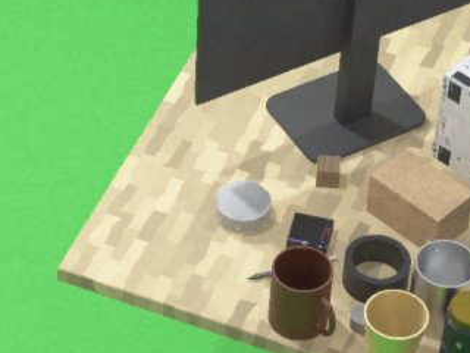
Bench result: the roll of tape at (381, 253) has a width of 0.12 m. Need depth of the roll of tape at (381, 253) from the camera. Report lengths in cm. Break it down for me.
Actual size ≈ 12.0 cm (as stated)
Endpoints: (342, 269), (409, 269)
Size in the image = 409 − 342 = 67 px
Focal length ≈ 1920 px
Distance = focal length × actual size / size in the image = 1920 × 12.0 / 67 = 343.9 cm
